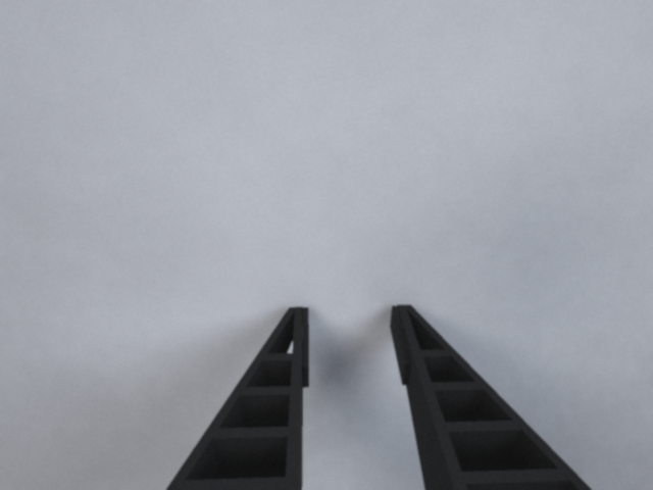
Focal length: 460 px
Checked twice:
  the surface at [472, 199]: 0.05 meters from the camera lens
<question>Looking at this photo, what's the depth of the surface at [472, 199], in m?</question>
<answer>0.05 meters.</answer>
